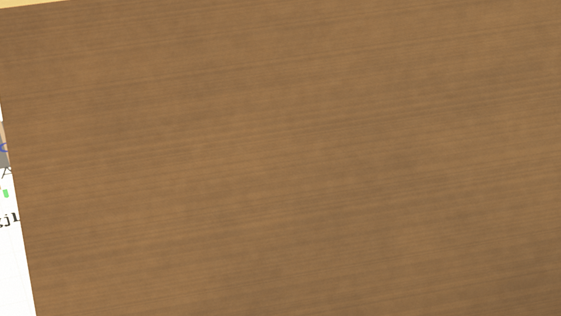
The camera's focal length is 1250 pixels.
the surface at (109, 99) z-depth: 35.5 centimeters
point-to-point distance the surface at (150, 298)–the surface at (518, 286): 12.9 centimeters
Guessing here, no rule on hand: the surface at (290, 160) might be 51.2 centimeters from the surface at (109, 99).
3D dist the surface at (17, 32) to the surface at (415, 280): 16.1 centimeters
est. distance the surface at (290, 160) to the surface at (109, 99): 6 centimeters
